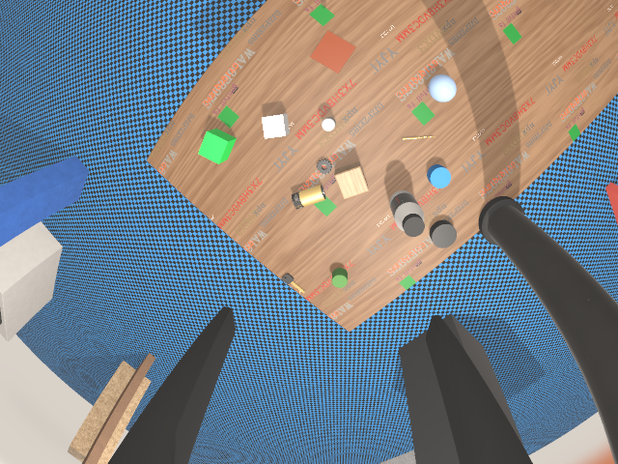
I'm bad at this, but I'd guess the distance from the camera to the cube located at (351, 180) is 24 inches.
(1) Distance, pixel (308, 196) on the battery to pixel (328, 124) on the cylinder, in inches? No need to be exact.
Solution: 5
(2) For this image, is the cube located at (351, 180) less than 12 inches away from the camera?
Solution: No.
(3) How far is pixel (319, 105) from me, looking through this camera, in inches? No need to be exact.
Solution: 17
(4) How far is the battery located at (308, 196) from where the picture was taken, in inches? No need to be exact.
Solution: 19
